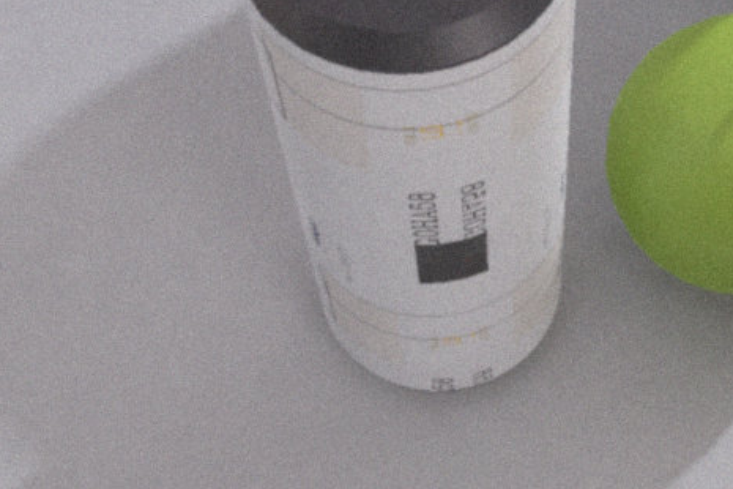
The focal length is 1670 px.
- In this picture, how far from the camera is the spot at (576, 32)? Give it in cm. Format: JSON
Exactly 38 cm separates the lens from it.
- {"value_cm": 38}
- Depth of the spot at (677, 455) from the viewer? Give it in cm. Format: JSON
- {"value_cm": 33}
